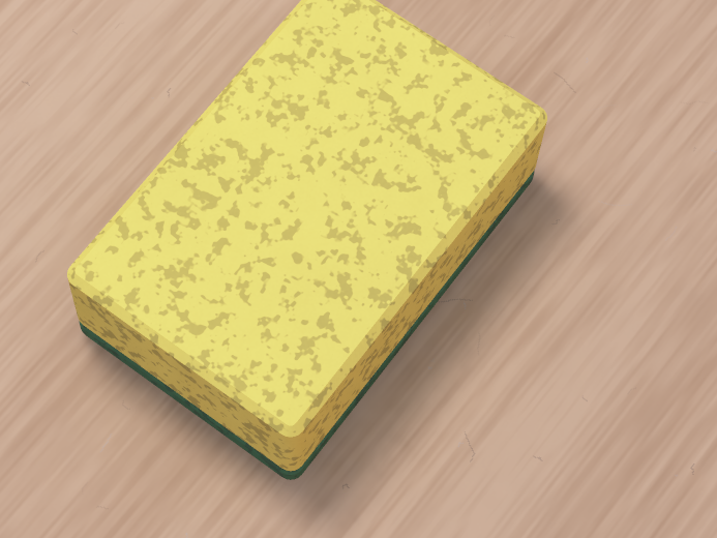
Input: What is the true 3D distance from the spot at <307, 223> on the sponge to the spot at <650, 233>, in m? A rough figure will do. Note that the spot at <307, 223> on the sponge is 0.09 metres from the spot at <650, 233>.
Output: 0.09 metres
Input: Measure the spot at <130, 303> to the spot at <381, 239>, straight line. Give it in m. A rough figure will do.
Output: 0.06 metres
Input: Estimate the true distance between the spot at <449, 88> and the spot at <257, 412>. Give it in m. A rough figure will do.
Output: 0.09 metres
